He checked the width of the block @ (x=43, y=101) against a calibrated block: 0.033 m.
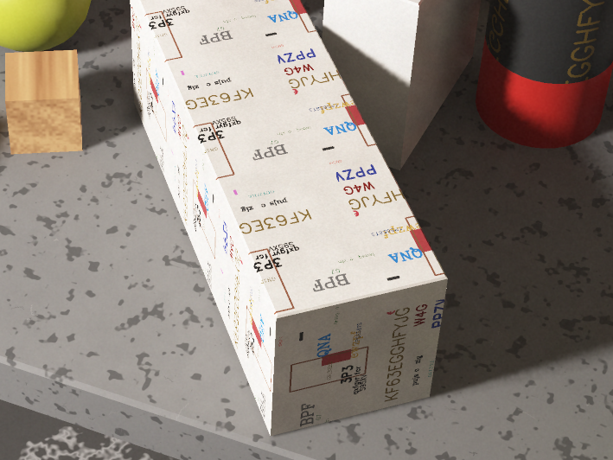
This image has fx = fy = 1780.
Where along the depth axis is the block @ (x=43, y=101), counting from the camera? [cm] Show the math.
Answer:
True span = 3.3 cm (as stated)
Opposite edges: (5, 103), (79, 100)
Apparent span = √((79 − 5)² + (103 − 100)²) = 74 px
Distance from the camera = focal length × true span ÷ apparent span = 1780 × 3.3 ÷ 74 = 79.4 cm
